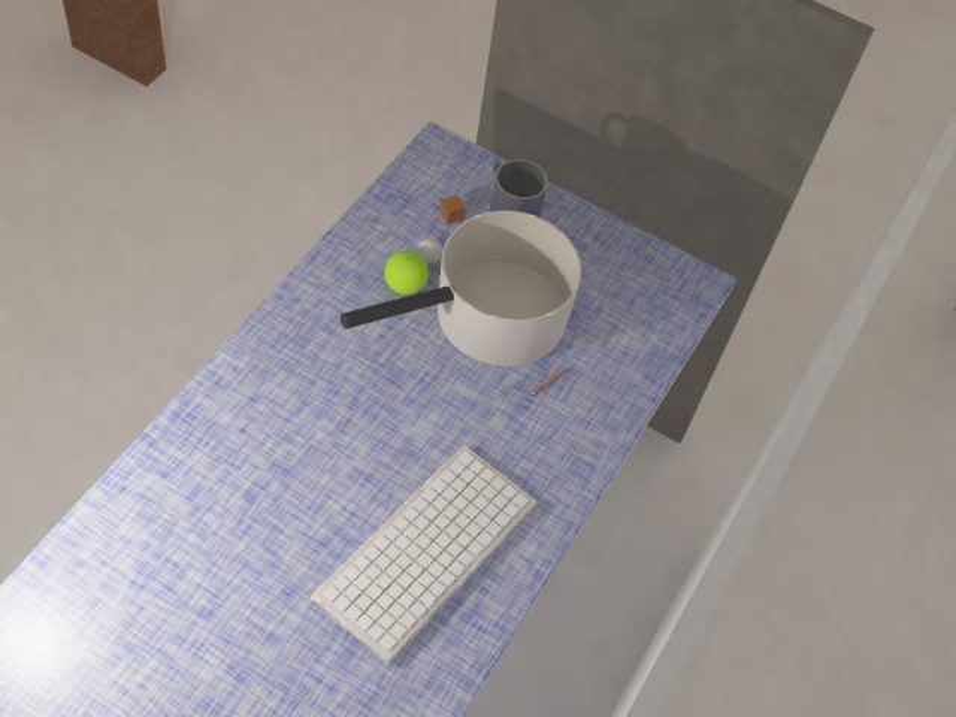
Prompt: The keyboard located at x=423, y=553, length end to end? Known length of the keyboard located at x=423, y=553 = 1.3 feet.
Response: The longest visible dimension of the keyboard located at x=423, y=553 is 1.3 feet.

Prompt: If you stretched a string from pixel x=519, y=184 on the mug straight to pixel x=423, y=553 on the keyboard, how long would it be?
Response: A straight line from pixel x=519, y=184 on the mug to pixel x=423, y=553 on the keyboard would be 2.8 feet long.

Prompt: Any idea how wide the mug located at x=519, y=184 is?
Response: The mug located at x=519, y=184 measures 0.3 feet across.

